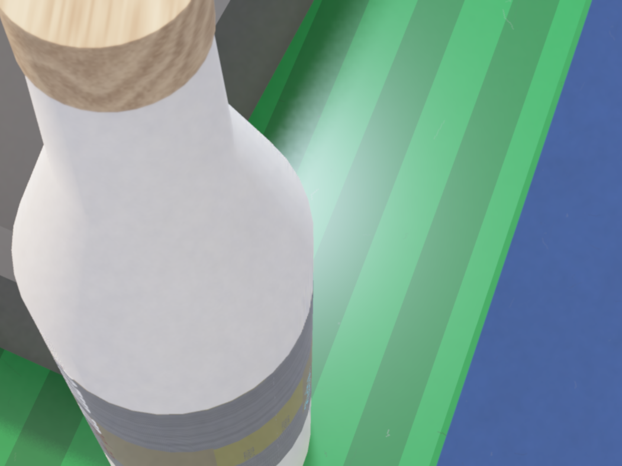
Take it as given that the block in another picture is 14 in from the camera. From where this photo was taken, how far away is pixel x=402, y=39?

17.5 in

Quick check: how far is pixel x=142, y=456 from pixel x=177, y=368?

2.6 in

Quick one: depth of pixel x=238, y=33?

15 in

